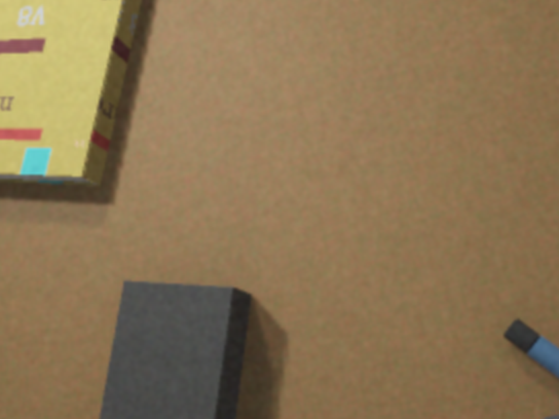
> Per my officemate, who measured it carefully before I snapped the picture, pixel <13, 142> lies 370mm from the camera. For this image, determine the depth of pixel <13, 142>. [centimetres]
37
